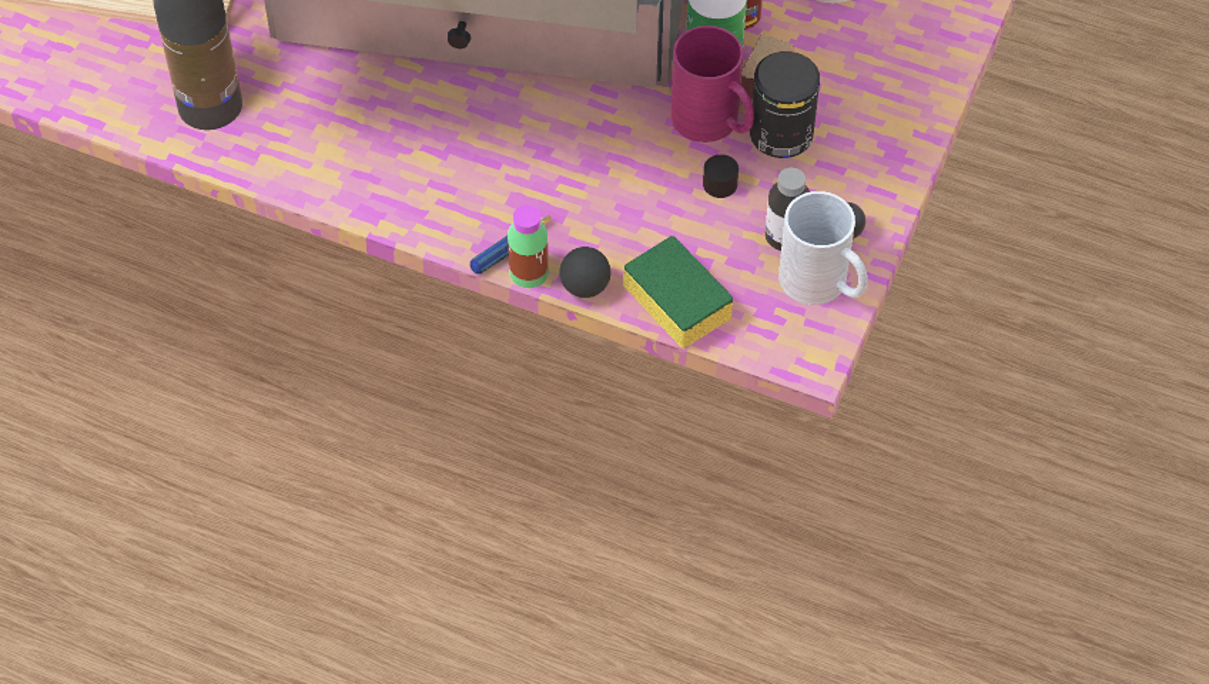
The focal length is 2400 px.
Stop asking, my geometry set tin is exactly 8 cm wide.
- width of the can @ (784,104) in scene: 7 cm
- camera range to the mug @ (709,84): 269 cm
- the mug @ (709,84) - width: 8 cm
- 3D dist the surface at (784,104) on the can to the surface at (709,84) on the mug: 9 cm
